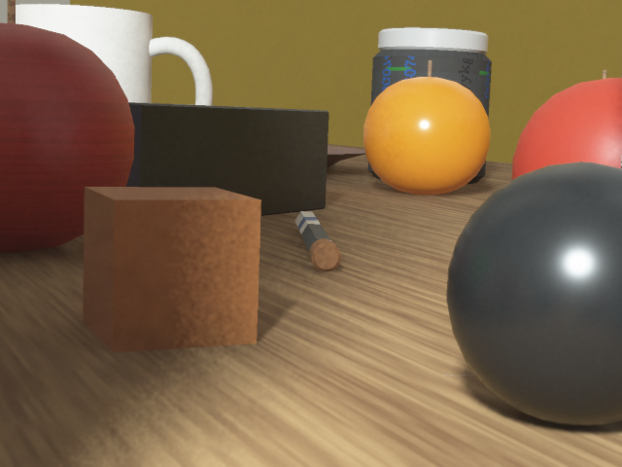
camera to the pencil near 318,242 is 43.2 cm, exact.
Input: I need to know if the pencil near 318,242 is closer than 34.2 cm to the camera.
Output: No.
